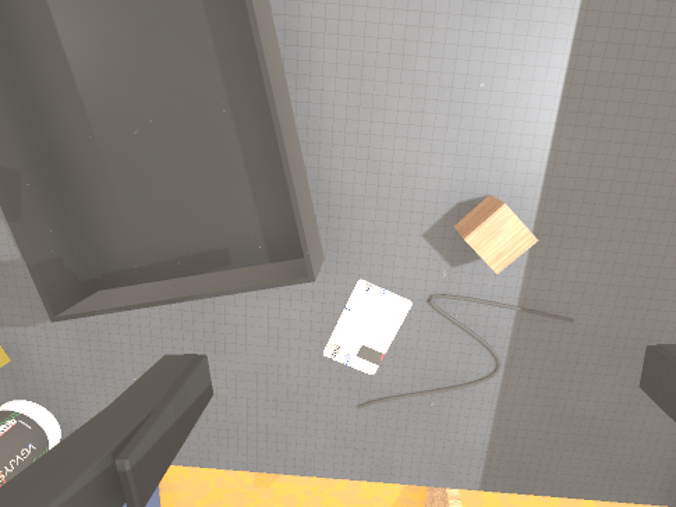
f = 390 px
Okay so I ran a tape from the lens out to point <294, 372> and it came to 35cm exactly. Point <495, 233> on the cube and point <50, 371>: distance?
About 39.7cm.
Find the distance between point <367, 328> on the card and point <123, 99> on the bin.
About 25.2cm.
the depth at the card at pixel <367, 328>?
About 32.9cm.
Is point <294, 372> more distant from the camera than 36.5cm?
No.
